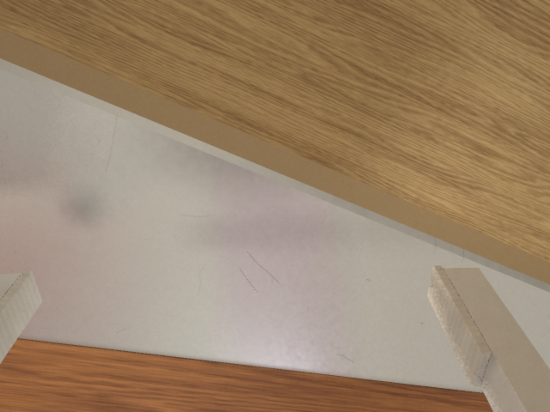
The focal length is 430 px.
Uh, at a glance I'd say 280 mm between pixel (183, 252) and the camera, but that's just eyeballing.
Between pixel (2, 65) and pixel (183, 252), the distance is 72 mm.
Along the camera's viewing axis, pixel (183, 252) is 140 mm out.
